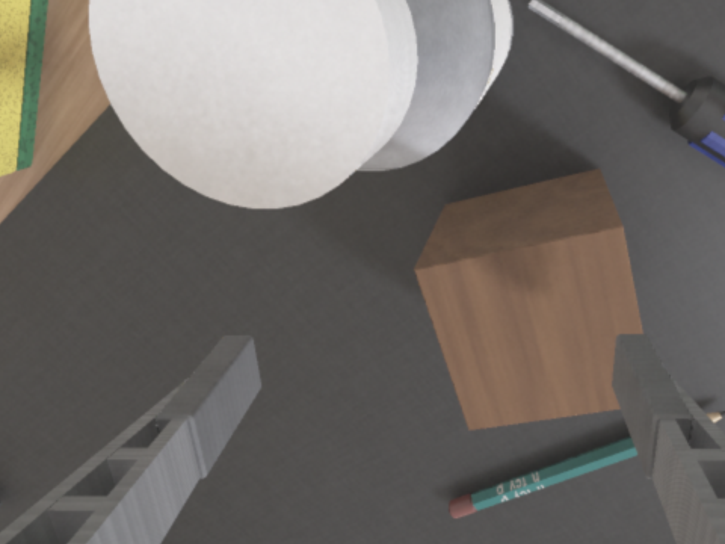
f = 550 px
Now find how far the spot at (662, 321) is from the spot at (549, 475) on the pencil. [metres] 0.08
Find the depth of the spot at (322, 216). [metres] 0.204
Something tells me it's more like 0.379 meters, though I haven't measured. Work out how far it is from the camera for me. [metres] 0.204
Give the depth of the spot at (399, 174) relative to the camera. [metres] 0.189
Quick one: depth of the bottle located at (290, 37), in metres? 0.053
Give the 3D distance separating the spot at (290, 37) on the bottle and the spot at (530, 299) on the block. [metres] 0.102
